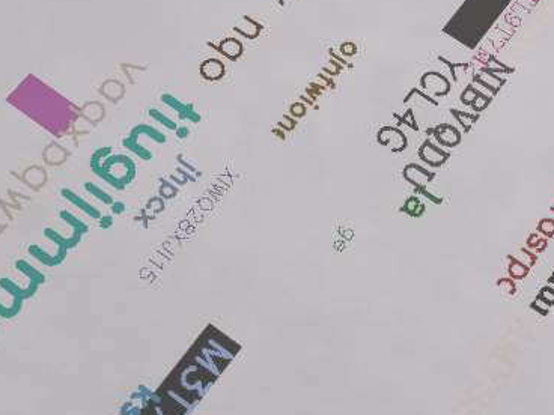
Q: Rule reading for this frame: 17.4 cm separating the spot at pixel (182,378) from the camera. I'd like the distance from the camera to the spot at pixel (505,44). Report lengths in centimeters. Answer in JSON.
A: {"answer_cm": 19.3}
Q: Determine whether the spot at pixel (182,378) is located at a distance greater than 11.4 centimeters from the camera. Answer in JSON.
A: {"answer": true}
